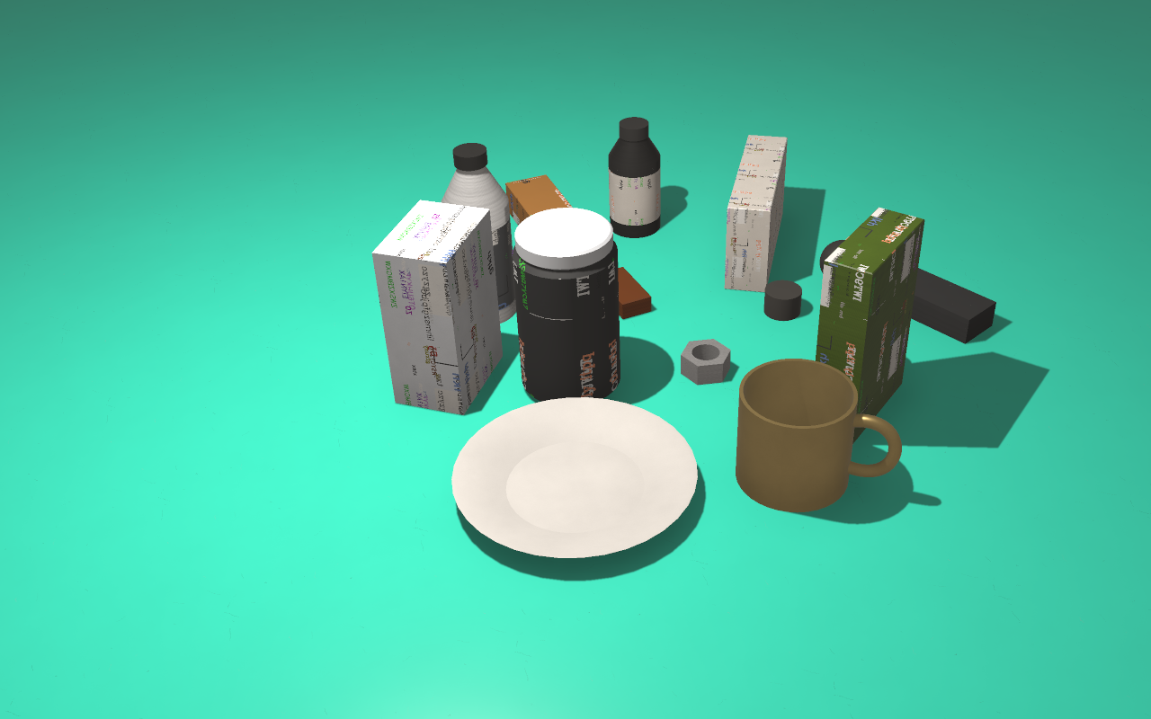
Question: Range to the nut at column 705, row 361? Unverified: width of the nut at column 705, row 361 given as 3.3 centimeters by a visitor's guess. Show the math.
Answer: True size ≈ 4.2 cm
Edges: (681, 361), (729, 361)
Size in the image = 729 - 681 = 48 px
Focal length ≈ 1240 px
Depth = focal length · true size / size in the image = 1240 · 4.2 / 48 = 108.5 cm
